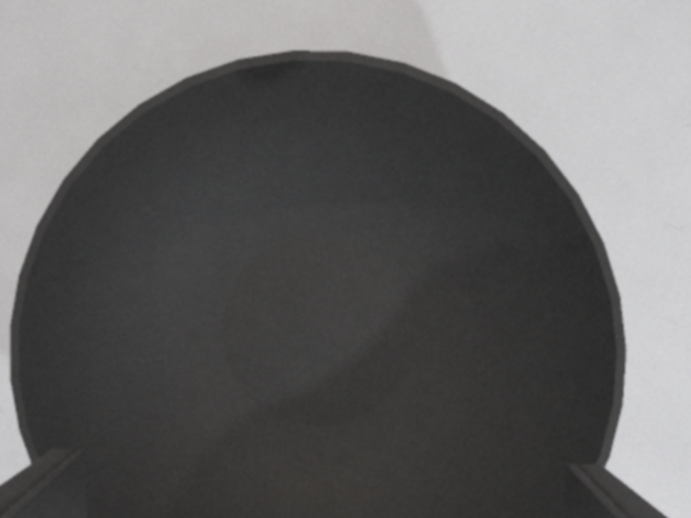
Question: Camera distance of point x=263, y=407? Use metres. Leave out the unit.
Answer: 0.251

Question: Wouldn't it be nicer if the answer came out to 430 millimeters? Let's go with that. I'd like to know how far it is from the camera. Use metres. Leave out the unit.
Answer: 0.251

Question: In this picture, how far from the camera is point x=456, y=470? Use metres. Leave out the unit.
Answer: 0.236

